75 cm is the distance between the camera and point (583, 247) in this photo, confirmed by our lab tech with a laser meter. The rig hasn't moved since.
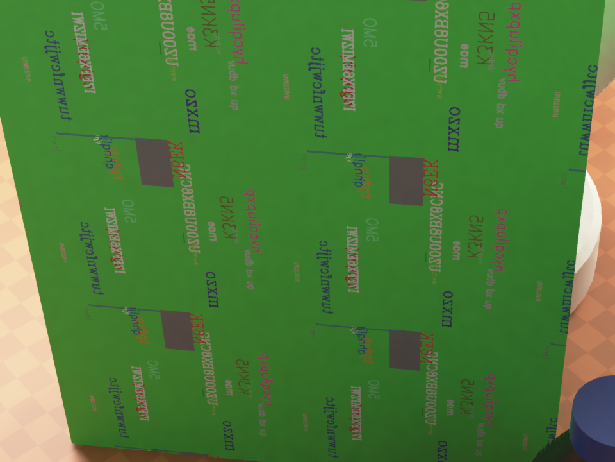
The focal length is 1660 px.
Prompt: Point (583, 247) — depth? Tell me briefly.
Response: 75 cm.

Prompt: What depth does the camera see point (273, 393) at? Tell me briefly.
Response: Depth: 68 cm.

